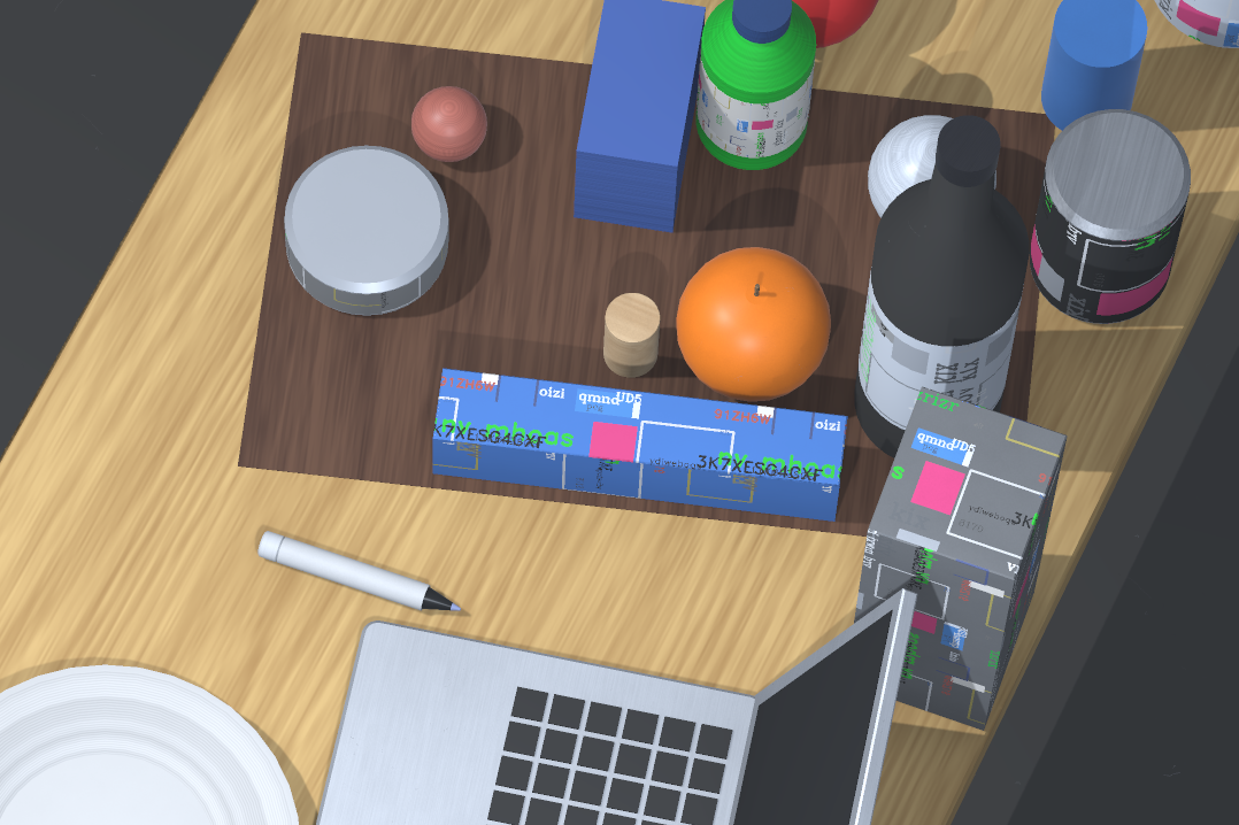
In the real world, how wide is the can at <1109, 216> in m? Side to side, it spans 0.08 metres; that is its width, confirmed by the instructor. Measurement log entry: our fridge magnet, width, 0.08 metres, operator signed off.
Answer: 0.08 metres
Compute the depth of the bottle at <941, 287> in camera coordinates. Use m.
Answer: 3.6 metres
